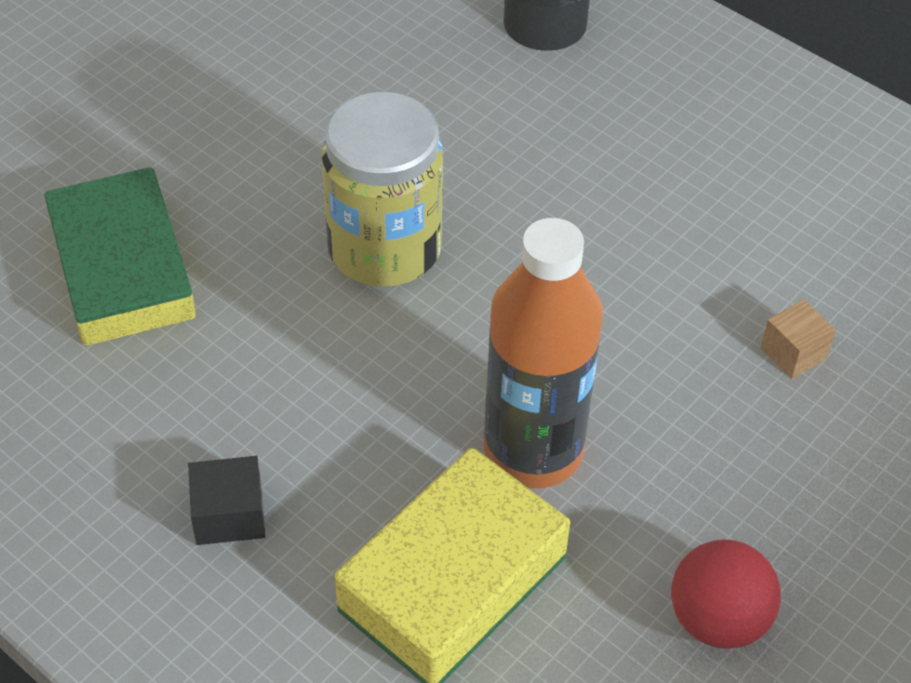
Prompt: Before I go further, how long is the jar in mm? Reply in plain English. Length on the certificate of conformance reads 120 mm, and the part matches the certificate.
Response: The span of the jar along its longest direction is 120 mm.

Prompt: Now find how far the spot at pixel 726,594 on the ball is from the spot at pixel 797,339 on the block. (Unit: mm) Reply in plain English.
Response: Taking depth into account, the spot at pixel 797,339 on the block and the spot at pixel 726,594 on the ball are 195 mm apart.

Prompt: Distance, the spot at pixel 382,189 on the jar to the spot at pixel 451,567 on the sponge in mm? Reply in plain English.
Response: The direct distance between the spot at pixel 382,189 on the jar and the spot at pixel 451,567 on the sponge works out to 230 mm.

